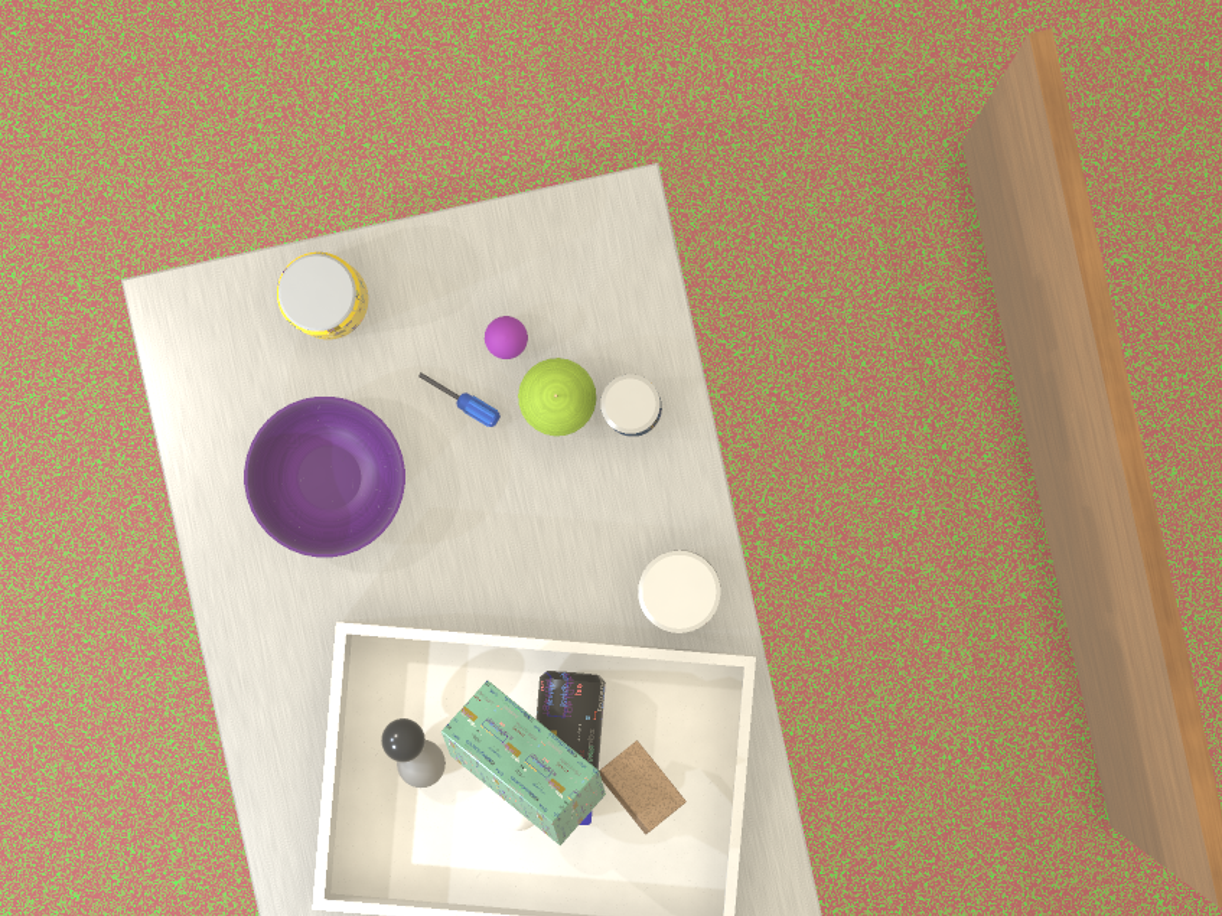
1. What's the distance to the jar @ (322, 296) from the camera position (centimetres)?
428 cm.
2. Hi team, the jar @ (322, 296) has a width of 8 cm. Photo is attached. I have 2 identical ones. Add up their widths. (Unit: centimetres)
16 cm.
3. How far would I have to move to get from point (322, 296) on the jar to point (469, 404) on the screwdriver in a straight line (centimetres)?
19 cm.
